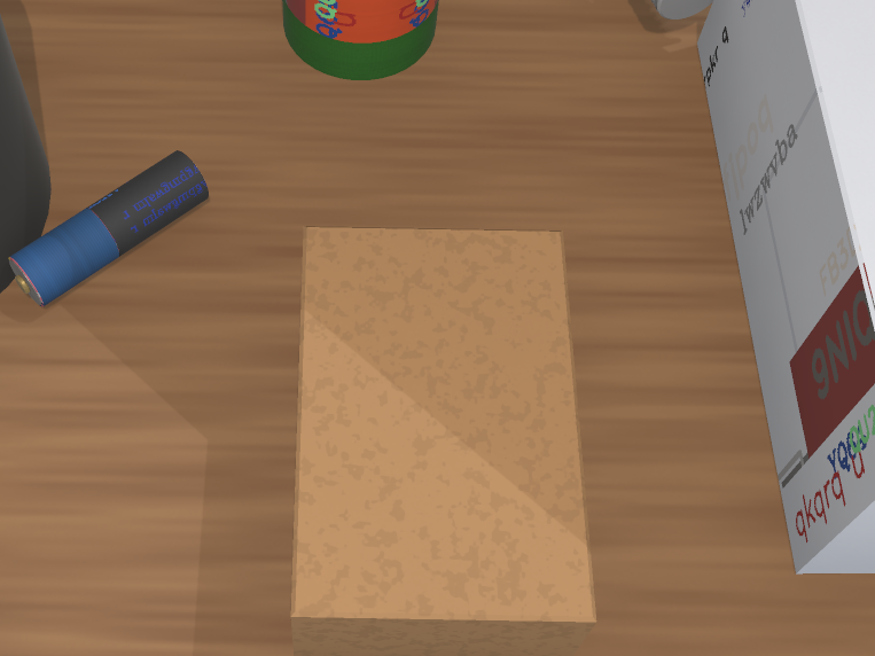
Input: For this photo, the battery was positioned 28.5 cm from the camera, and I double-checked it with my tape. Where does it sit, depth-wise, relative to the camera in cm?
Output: 28.5 cm
